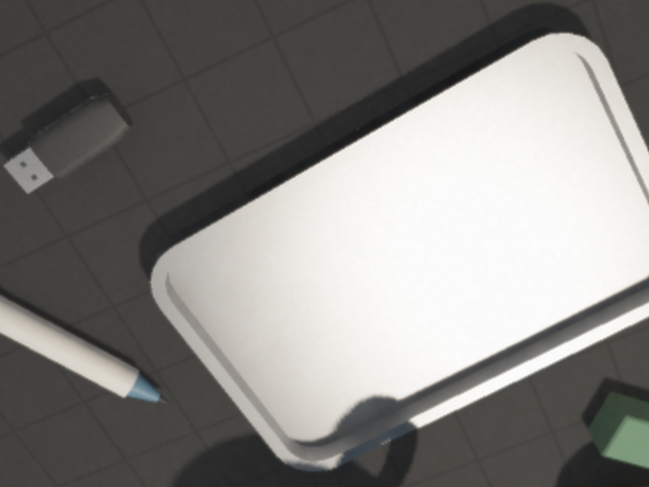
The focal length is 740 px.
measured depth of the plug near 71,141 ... 8.9 inches
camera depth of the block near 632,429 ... 11.2 inches
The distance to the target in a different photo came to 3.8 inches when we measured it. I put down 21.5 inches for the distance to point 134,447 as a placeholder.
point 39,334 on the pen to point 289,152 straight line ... 4.3 inches
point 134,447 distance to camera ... 11.6 inches
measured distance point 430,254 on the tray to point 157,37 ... 4.6 inches
